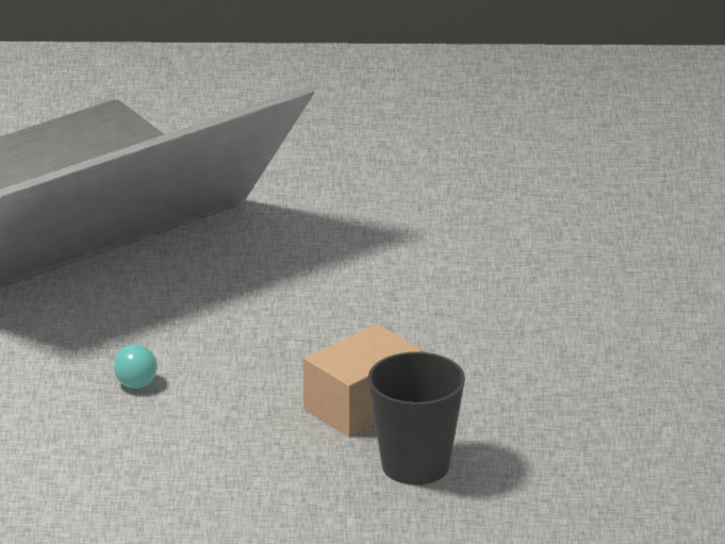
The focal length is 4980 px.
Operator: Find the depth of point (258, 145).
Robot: 466 centimetres
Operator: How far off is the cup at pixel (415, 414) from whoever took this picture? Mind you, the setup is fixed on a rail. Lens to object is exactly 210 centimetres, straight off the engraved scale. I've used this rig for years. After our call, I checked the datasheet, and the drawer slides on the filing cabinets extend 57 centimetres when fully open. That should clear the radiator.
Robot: 210 centimetres
